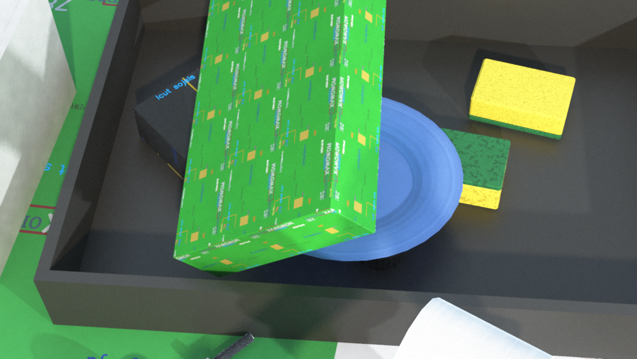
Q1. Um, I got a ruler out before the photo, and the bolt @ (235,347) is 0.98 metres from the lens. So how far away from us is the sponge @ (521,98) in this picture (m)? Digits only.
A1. 1.136

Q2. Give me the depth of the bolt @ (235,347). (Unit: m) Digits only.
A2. 0.98

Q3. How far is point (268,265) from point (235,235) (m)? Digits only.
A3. 0.156

